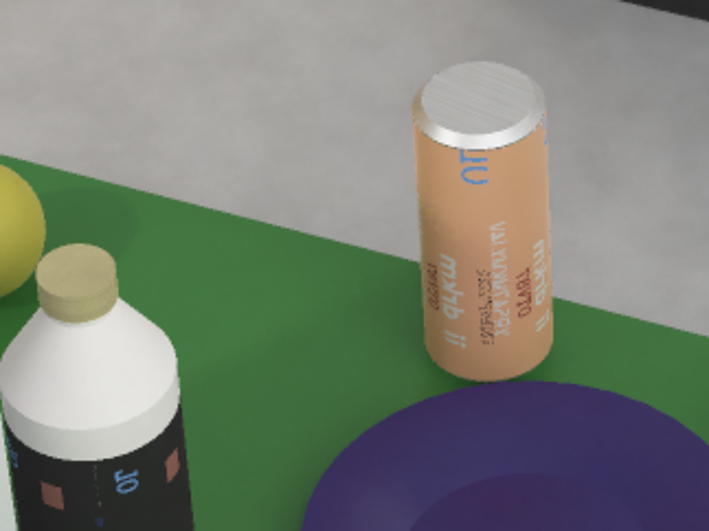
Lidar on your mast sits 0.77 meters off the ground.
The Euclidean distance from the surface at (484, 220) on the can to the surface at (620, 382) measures 0.11 meters.
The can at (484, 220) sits 1.92 meters from the camera.
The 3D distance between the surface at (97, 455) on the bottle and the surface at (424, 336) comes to 0.22 meters.
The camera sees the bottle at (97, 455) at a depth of 1.82 meters.
